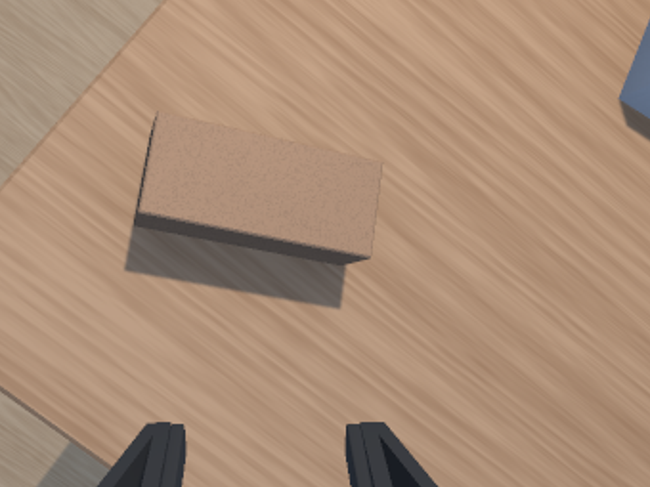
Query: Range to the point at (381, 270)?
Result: 28.3 cm.
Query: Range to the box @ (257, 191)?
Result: 23.4 cm.
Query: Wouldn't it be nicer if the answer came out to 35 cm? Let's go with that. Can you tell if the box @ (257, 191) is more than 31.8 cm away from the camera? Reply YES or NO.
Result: NO.
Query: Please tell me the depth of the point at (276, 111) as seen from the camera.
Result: 27.6 cm.
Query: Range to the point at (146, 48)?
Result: 25.9 cm.
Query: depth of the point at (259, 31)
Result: 27.8 cm.
